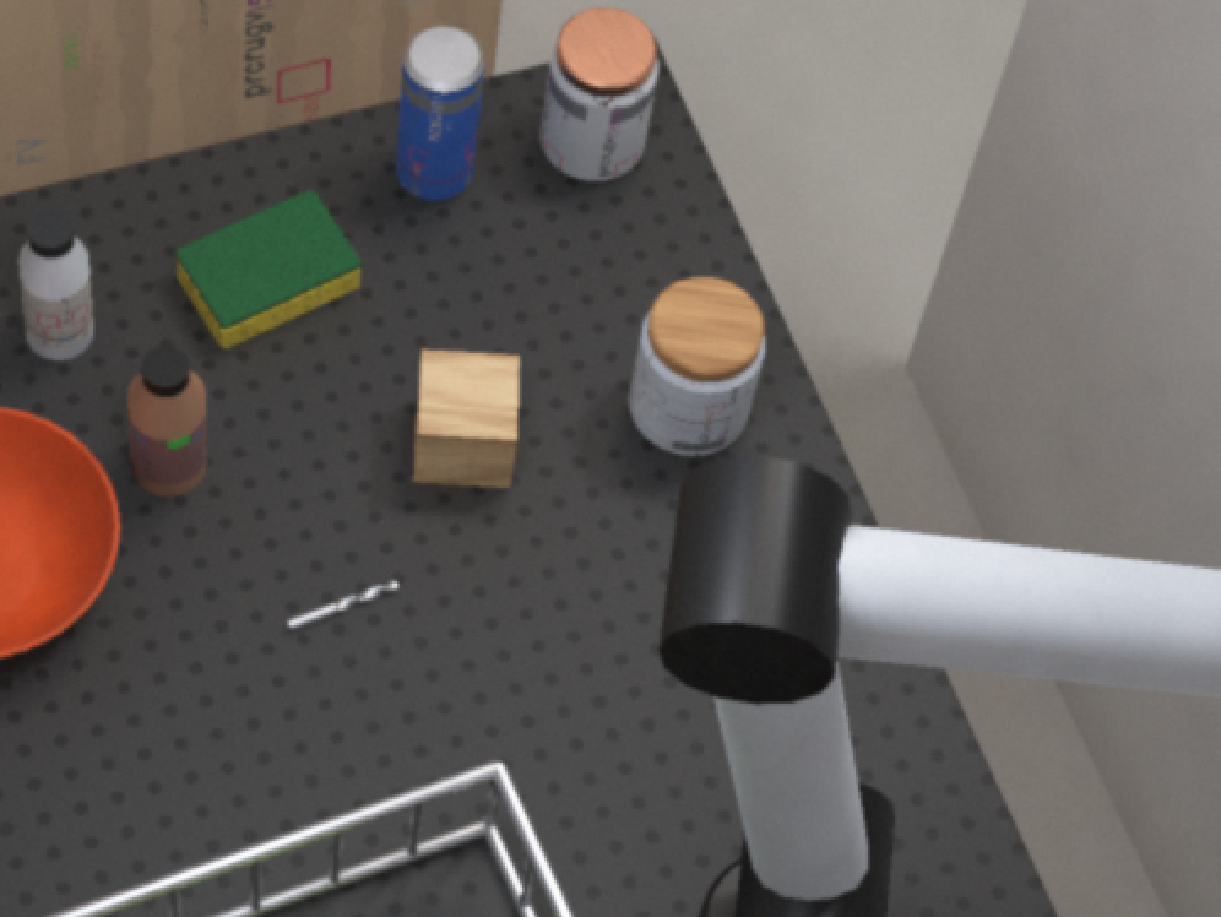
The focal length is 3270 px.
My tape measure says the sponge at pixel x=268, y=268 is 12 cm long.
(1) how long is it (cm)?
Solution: 12 cm
